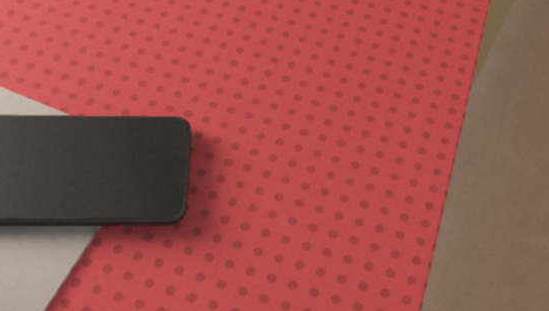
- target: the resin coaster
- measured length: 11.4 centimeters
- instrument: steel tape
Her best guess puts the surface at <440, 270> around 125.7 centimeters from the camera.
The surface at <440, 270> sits 107 centimeters from the camera.
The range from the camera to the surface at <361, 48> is 41.8 centimeters.
